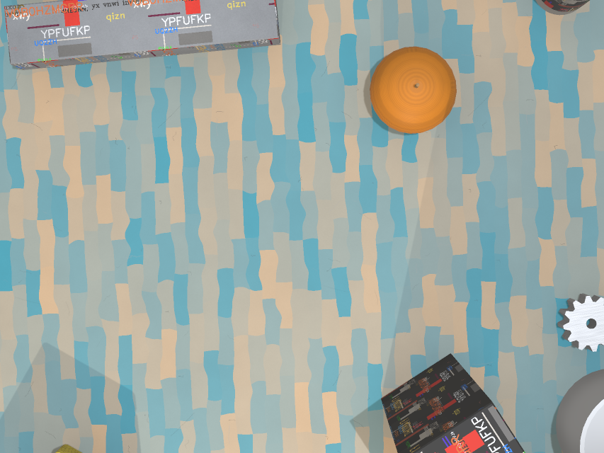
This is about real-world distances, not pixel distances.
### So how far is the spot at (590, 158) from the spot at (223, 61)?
approx. 28.3 centimetres

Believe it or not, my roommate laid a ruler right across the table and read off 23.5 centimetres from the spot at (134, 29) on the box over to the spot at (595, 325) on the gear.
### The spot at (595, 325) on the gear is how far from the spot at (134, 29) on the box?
23.5 centimetres

